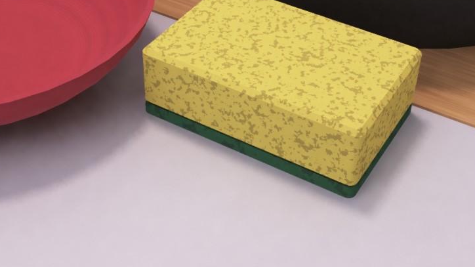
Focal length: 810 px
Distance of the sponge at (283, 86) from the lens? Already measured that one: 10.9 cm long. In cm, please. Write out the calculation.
Actual size = 10.9 cm, as given
Edges: (165, 30), (398, 130)
Size in the image = √((398 − 165)² + (130 − 30)²) = 254 px
Depth = focal length × actual size / size in the image = 810 × 10.9 / 254 = 34.8 cm
